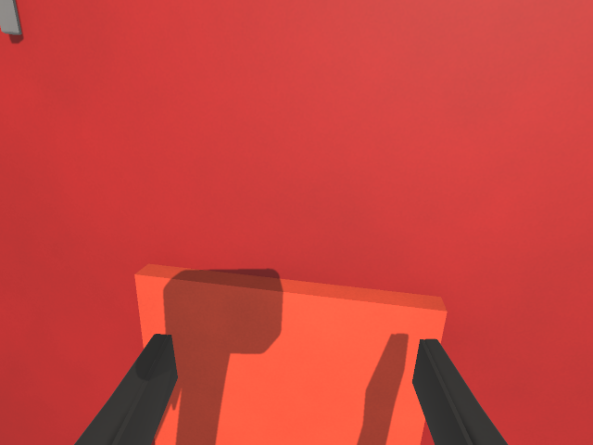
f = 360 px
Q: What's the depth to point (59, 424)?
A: 16.6 centimetres
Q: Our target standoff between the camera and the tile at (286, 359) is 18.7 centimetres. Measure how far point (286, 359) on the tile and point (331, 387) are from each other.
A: 1.8 centimetres
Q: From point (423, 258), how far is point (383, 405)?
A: 5.3 centimetres
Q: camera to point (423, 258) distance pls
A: 11.2 centimetres
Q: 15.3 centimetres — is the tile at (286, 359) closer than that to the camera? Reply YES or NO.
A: YES
